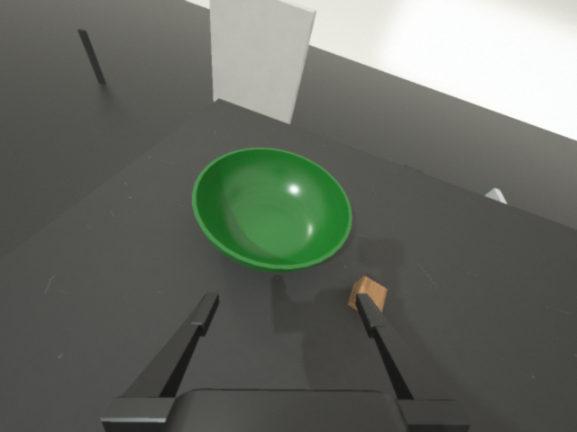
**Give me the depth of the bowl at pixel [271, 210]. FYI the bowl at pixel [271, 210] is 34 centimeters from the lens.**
34 centimeters, going by the figure you gave.

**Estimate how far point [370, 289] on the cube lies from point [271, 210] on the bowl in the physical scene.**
I get 17.3 centimeters.

